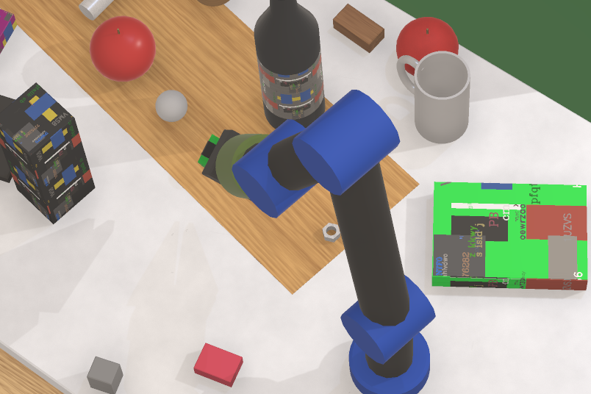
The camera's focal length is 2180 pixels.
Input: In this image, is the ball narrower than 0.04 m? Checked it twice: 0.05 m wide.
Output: No.
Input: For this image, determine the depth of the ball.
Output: About 3.44 m.
